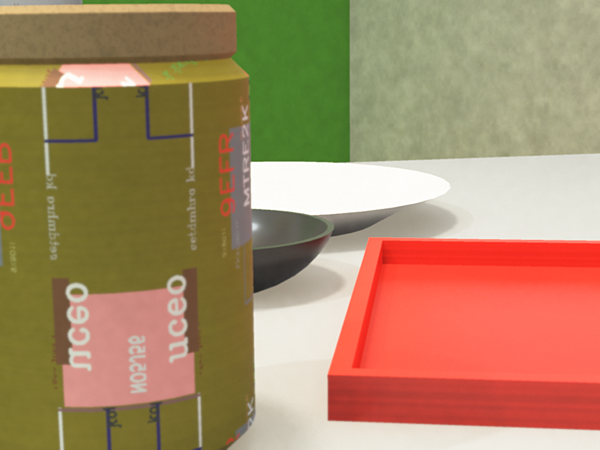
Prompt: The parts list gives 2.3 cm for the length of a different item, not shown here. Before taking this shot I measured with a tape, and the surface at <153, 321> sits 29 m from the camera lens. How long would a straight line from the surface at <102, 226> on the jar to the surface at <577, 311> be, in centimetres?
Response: 24.7 cm

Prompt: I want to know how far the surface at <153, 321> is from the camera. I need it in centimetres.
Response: That 29 m doesn't fit this picture. I'd estimate 29 cm.

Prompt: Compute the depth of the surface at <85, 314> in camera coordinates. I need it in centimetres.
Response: 28.6 cm

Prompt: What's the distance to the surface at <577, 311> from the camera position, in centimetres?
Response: 46.2 cm

